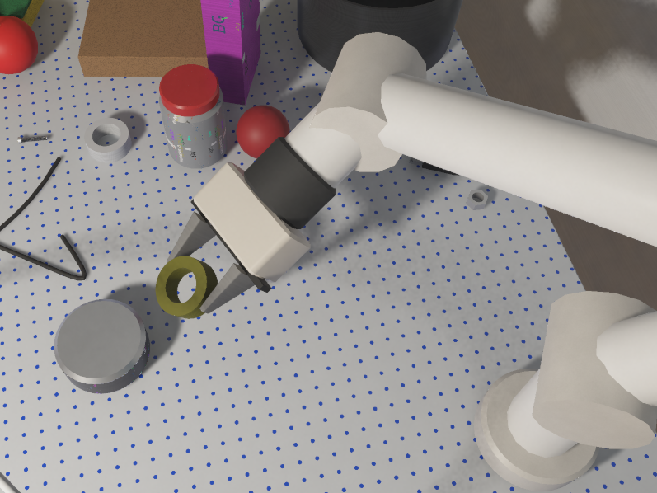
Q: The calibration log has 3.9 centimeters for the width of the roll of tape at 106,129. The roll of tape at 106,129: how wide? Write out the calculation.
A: Real span = 3.9 cm (given)
So the width is 3.9 cm.
